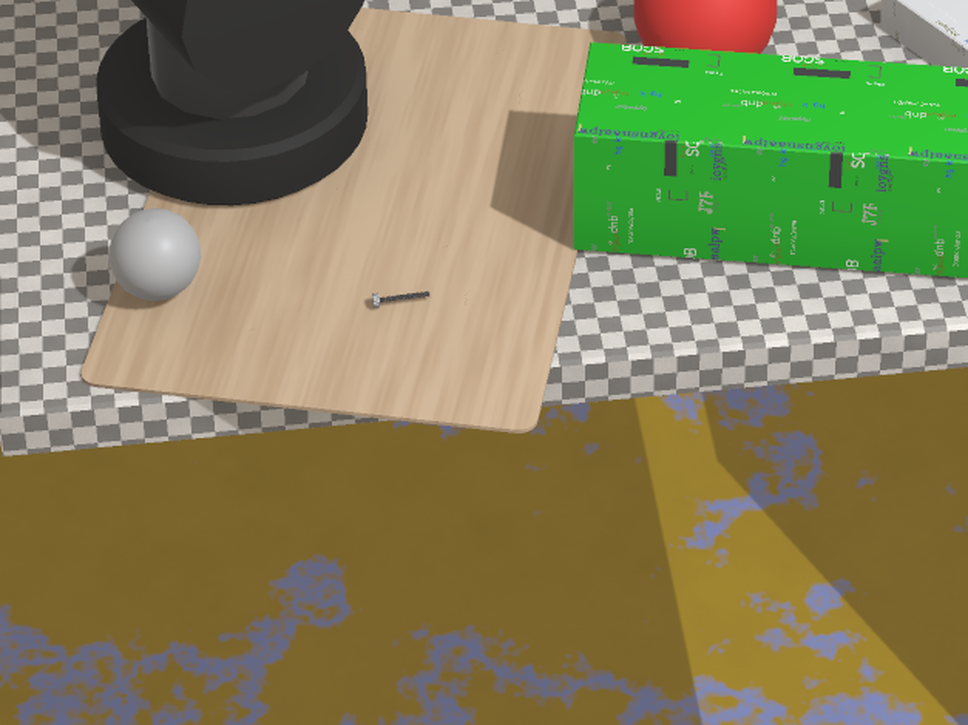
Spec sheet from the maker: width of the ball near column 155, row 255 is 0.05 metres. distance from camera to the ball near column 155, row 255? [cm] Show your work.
Actual size ≈ 5.0 cm (given)
Edge pixels: (108, 254), (199, 254)
Size in the image = 199 - 108 = 91 px
Focal length ≈ 3670 px
Depth = focal length * actual size / size in the image = 3670 * 5.0 / 91 = 201.6 cm
